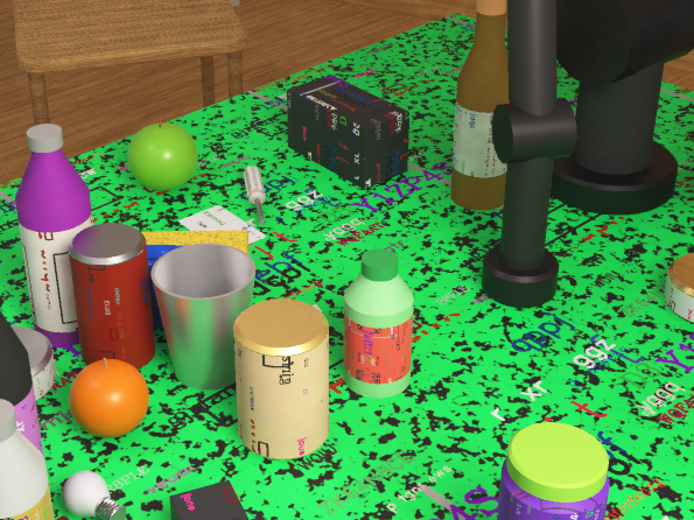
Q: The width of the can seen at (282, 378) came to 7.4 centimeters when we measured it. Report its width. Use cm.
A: 7.4 cm
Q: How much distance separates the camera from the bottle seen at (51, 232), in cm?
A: The depth is 108.6 cm.
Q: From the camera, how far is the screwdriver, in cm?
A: The depth is 136.2 cm.
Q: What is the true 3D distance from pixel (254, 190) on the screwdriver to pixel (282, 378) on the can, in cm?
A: It comes to 43.8 cm.
